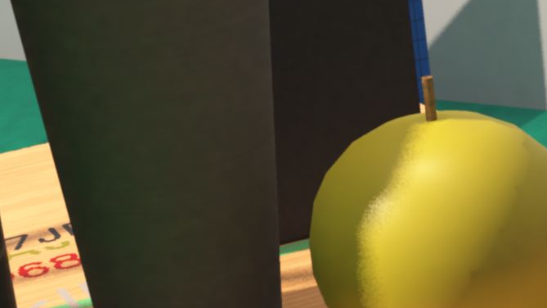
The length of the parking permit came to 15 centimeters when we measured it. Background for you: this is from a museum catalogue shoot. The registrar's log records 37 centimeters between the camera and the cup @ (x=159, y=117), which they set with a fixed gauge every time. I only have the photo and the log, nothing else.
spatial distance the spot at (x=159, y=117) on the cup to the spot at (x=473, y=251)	8 centimeters
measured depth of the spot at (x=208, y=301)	39 centimeters
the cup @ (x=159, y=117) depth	37 centimeters
